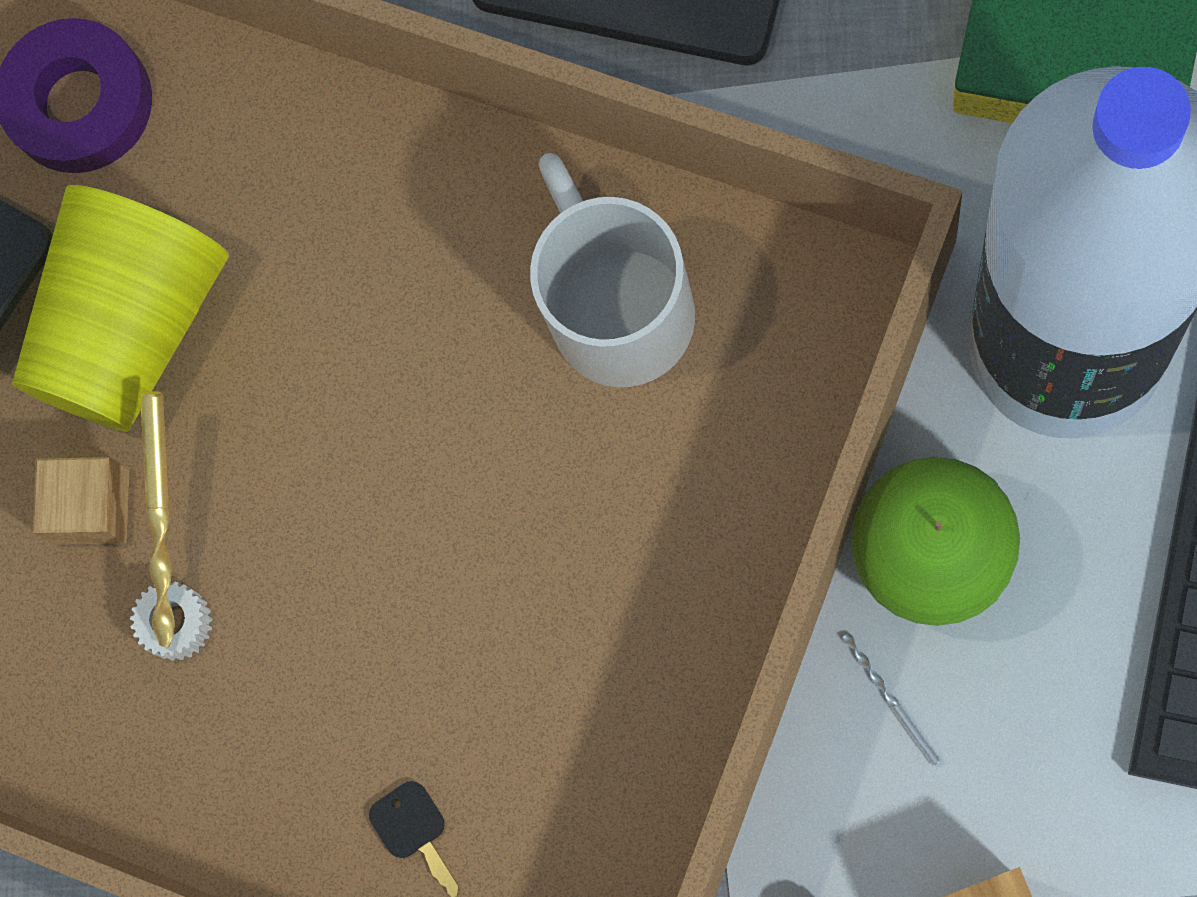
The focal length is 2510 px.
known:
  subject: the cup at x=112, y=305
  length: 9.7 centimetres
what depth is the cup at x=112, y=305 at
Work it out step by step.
Physical size ≈ 9.7 cm (your figure)
Edge pixels: (71, 413), (152, 209)
Size in pixels = √((152 − 71)² + (413 − 209)²) = 219 px
Distance from the camera = focal length × physical size ÷ size in pixels = 2510 × 9.7 ÷ 219 = 111.2 cm
